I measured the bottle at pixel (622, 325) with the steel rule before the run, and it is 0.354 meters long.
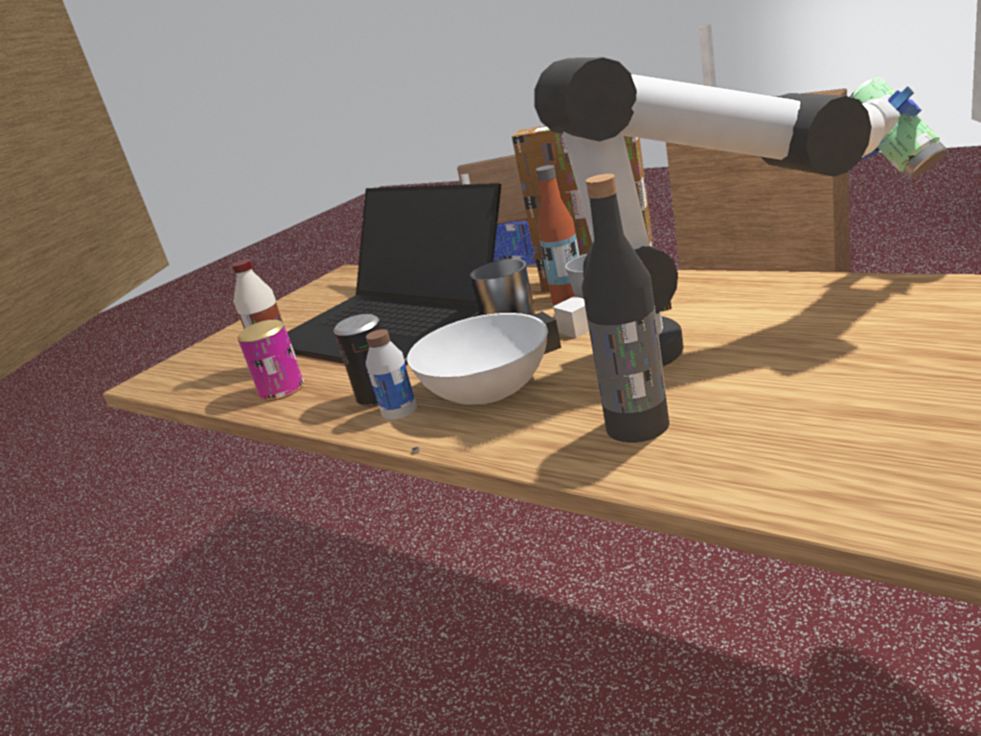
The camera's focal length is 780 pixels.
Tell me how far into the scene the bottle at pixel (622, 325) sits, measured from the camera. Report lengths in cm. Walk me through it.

Actual span = 35.4 cm (as stated)
Endpoints: (598, 176), (642, 440)
Span in pixels = sqrt((642 - 598)^2 + (440 - 176)^2) = 268 px
Depth = focal length * actual span / span in pixels = 780 * 35.4 / 268 = 103.0 cm
